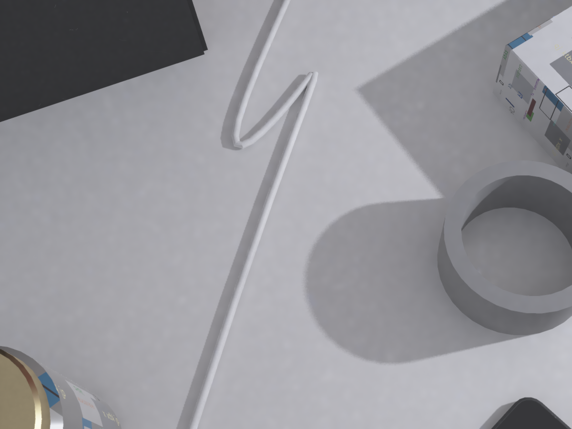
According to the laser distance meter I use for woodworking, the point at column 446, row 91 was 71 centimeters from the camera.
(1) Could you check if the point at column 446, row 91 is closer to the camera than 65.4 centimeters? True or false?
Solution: False
